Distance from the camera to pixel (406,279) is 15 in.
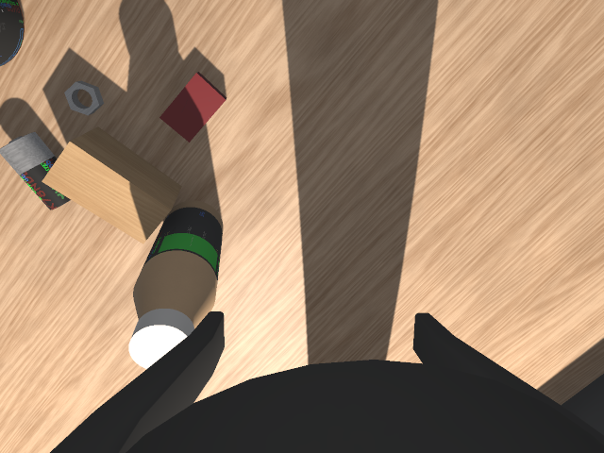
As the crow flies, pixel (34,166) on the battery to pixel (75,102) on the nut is 2.1 in.
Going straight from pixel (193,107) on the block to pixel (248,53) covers 2.2 in.
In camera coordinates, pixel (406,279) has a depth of 15 in.
